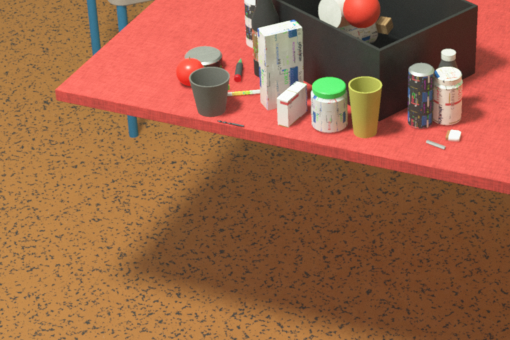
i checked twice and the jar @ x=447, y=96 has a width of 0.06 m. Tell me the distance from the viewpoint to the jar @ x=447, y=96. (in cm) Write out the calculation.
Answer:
Actual size = 6.0 cm (your figure)
Opposite edges: (434, 96), (461, 96)
Apparent size = 461 - 434 = 27 px
Focal length: about 1420 px
Distance from the camera = focal length * actual size / apparent size = 1420 * 6.0 / 27 = 315.6 cm
